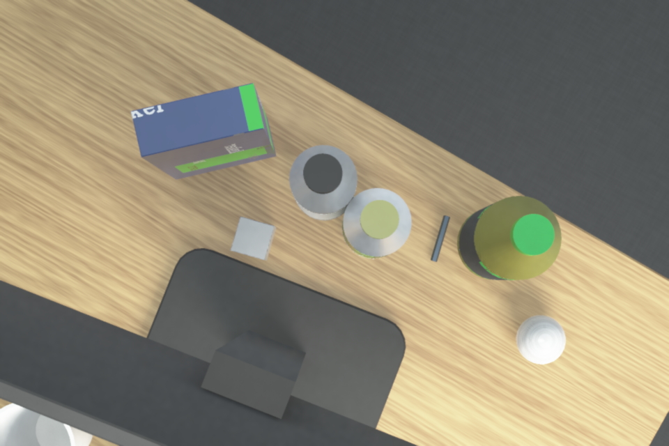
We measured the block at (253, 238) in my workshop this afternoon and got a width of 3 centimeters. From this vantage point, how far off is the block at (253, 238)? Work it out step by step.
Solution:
Real size = 3.0 cm (given)
Edge pixels: (236, 233), (271, 243)
Size in pixels = √((271 - 236)² + (243 - 233)²) = 36 px
Focal length ≈ 1060 px
Depth = focal length × real size / size in pixels = 1060 × 3.0 / 36 = 88.3 cm
